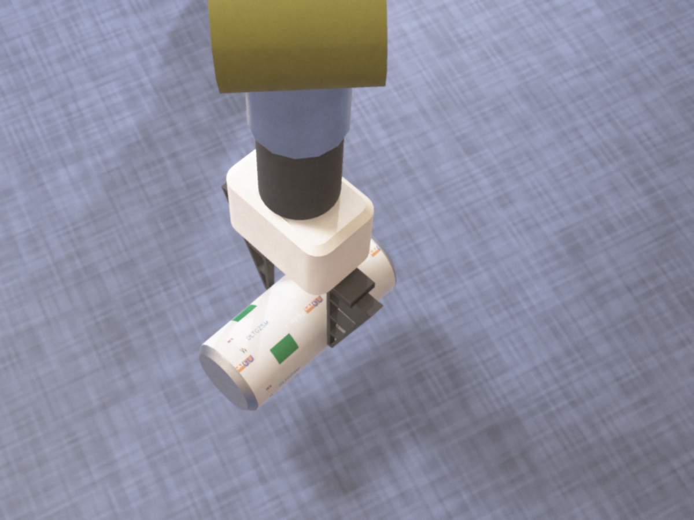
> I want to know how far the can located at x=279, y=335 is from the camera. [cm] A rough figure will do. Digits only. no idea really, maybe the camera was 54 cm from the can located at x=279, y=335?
65
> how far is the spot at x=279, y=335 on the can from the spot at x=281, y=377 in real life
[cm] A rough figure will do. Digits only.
3
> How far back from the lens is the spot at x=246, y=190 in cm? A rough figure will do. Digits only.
56
